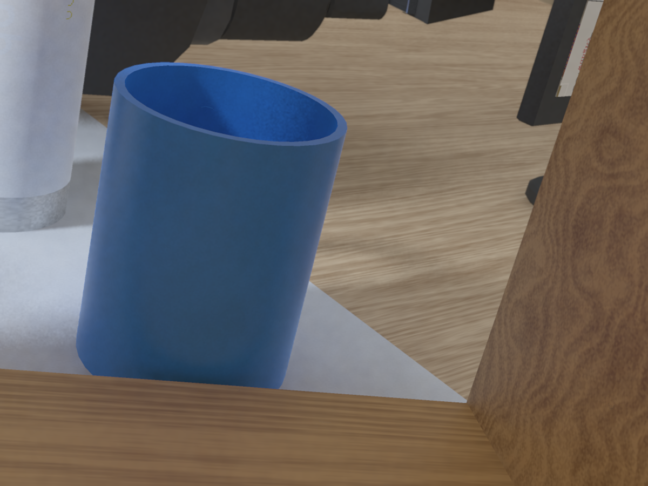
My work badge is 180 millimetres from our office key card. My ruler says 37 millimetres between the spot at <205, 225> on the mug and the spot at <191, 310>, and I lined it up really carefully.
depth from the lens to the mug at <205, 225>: 375 millimetres
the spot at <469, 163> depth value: 814 millimetres
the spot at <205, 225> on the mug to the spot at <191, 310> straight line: 37 millimetres
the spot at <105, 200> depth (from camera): 396 millimetres
